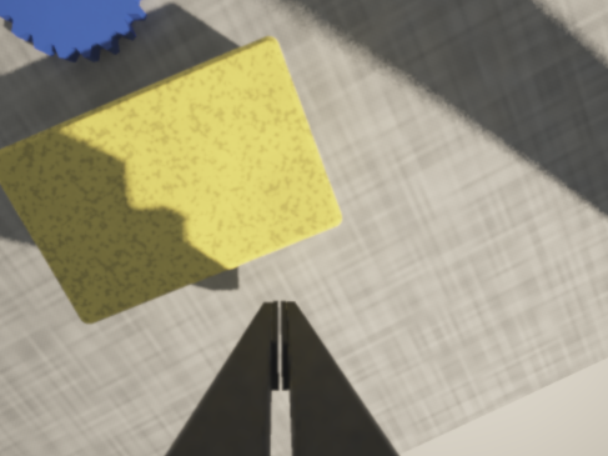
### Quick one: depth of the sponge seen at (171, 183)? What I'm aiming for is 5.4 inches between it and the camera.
4.1 inches

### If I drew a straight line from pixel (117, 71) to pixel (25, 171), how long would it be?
2.2 inches

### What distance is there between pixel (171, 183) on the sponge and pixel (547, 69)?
6.3 inches

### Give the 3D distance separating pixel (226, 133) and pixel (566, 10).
5.9 inches

